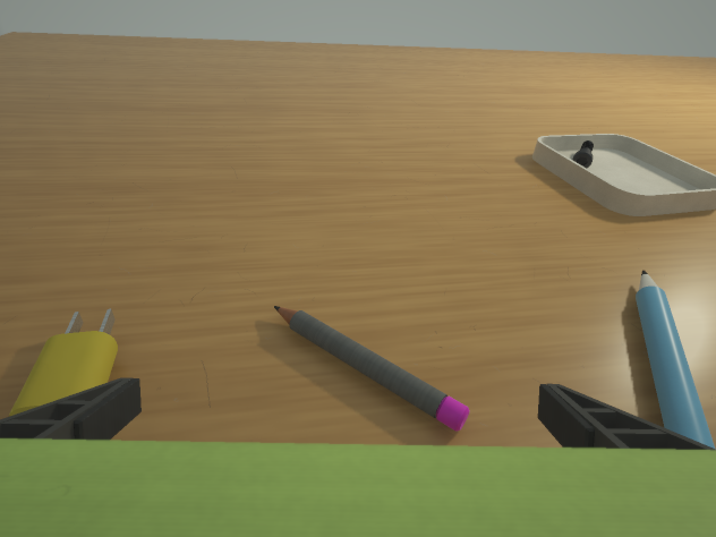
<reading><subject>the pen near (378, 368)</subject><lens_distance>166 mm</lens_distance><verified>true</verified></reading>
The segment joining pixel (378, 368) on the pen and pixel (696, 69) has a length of 1028 mm.
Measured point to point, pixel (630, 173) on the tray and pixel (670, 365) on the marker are 248 mm apart.
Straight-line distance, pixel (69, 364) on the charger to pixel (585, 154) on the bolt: 375 mm.
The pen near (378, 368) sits 166 mm from the camera.
